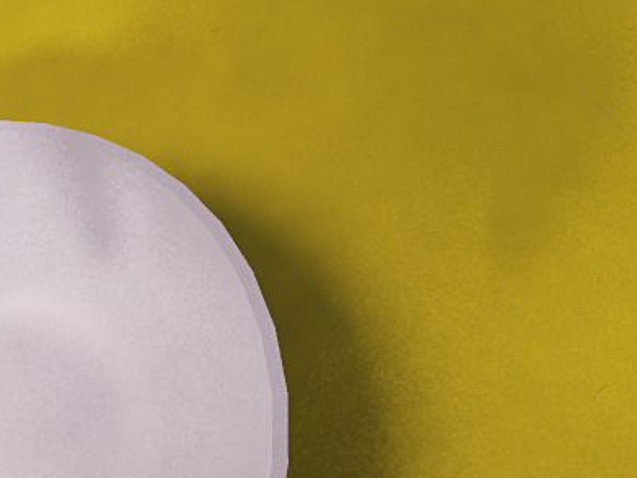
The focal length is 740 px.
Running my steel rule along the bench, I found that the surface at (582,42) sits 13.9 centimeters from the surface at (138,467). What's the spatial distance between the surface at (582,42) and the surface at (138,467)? 13.9 centimeters
